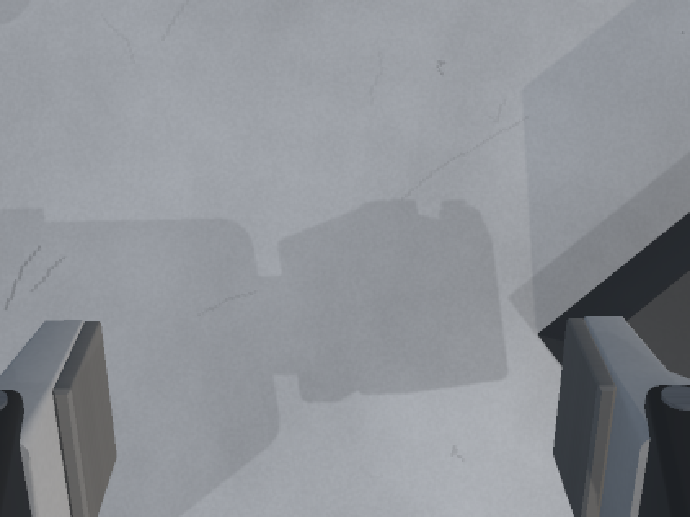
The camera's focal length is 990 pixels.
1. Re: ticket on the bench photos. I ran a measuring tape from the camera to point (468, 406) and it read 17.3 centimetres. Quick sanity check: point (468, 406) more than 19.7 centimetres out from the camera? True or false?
False.
